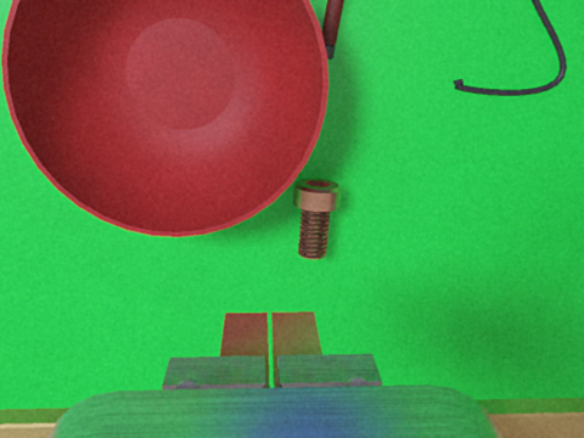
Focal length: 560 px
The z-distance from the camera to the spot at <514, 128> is 14.9 in.
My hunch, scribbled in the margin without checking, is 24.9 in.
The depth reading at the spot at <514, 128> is 14.9 in.
